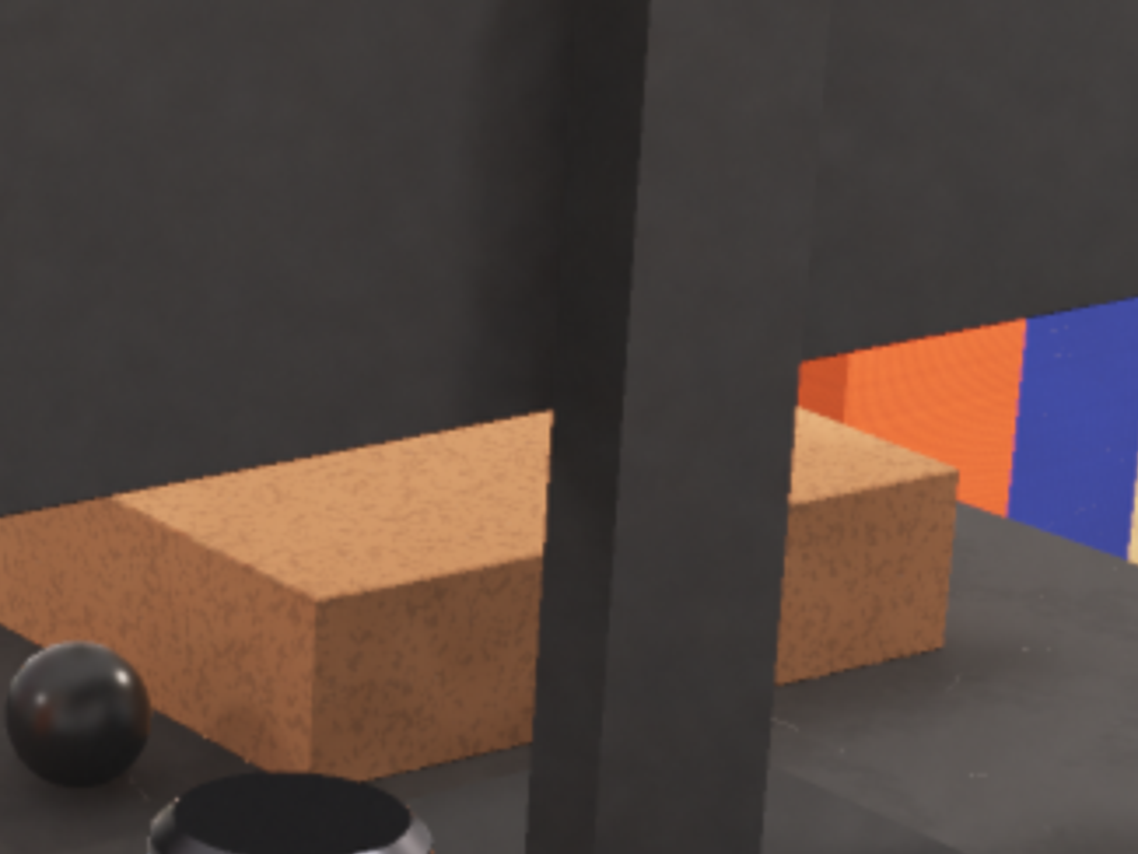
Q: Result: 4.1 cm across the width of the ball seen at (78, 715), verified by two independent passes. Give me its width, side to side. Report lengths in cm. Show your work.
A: True size = 4.1 cm (given)
So the width is 4.1 cm.
